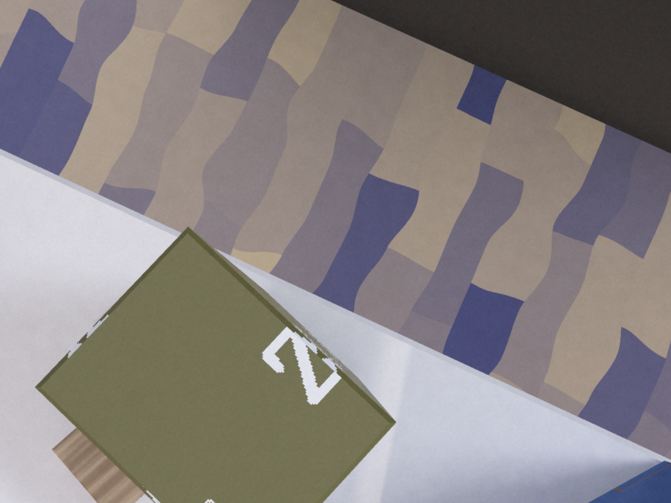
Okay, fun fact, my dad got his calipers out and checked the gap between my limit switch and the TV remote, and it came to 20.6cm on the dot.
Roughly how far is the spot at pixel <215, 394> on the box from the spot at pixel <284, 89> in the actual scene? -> 98.2cm.
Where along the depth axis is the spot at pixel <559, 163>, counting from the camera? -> 110cm.
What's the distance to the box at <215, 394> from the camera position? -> 14.6cm.
